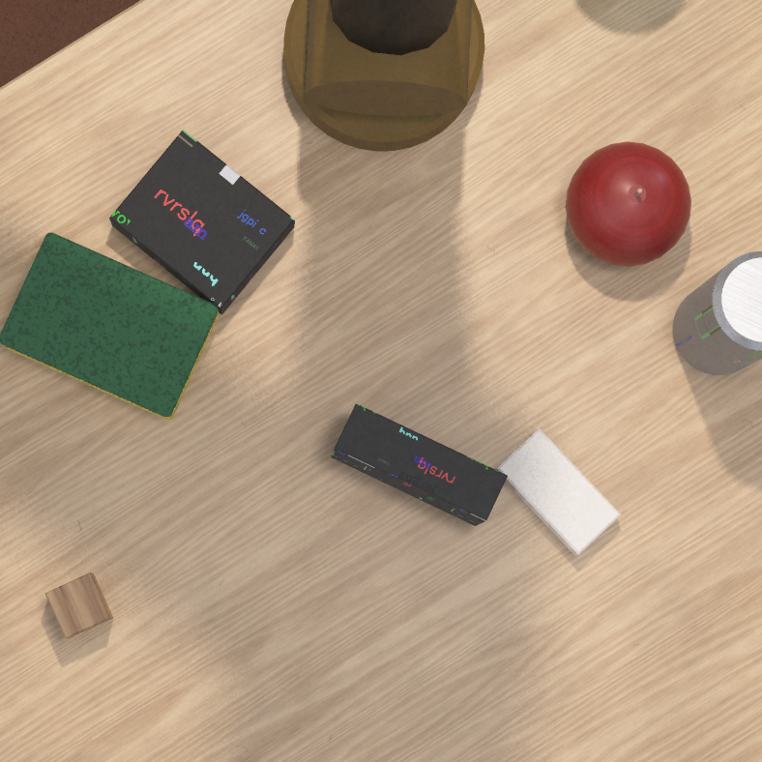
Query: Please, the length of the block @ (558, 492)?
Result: 0.2ft
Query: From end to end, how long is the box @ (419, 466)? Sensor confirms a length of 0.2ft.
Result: 0.2ft
